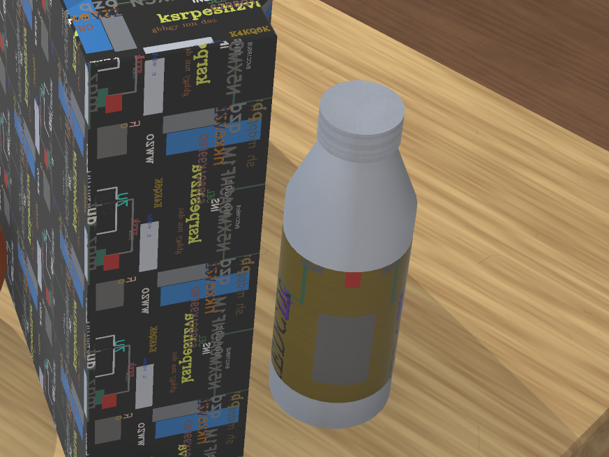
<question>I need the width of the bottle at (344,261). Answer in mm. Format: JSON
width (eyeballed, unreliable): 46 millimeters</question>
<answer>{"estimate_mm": 47}</answer>
